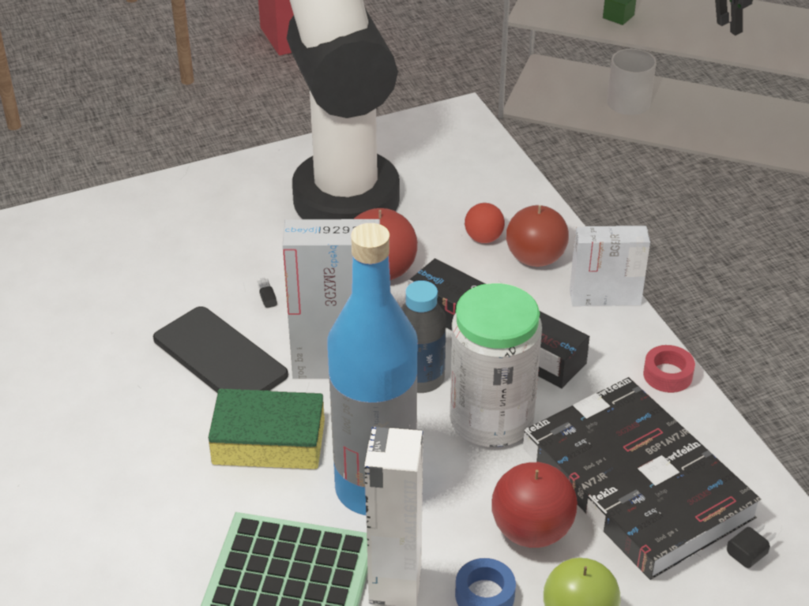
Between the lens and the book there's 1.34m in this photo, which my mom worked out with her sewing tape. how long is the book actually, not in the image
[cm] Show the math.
Distance from the camera: about 134.0 cm (as stated)
Edges: (575, 404), (710, 544)
Size in pixels = sqrt((710 - 575)^2 + (544 - 404)^2) = 194 px
Focal length: about 1450 px
Actual size = distance from the camera * size in pixels / focal length = 134.0 * 194 / 1450 = 17.9 cm
